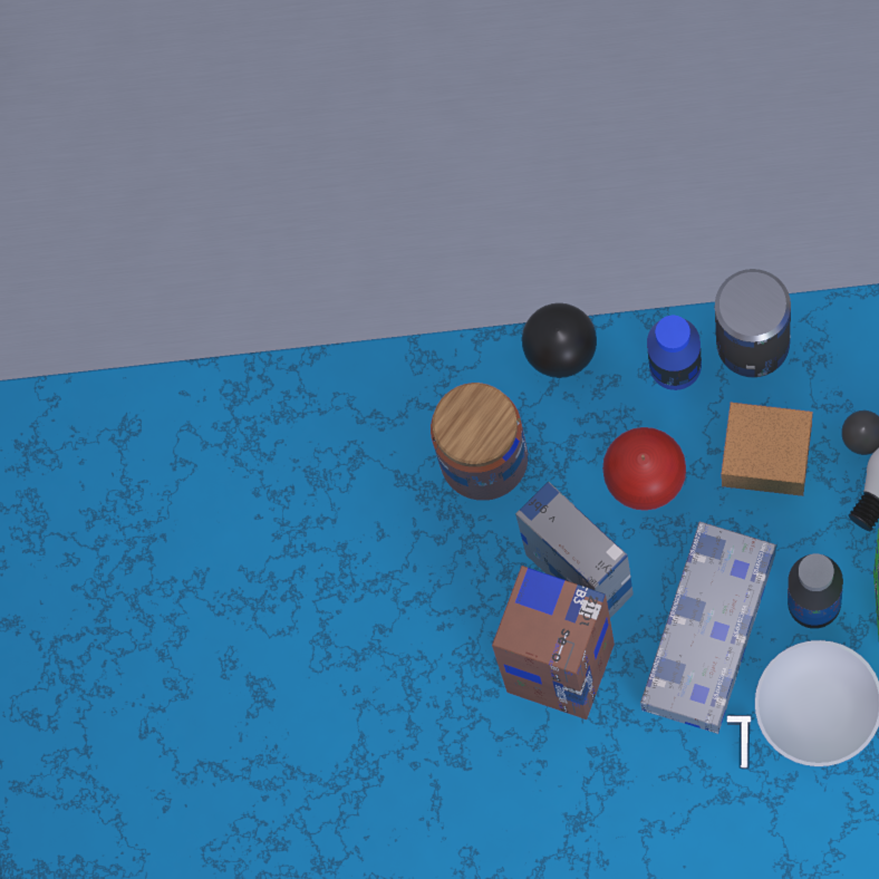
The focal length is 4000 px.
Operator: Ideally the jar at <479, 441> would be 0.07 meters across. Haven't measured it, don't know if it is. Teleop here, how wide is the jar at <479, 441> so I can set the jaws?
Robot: 0.08 meters.
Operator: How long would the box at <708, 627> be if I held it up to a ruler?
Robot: 0.17 meters.
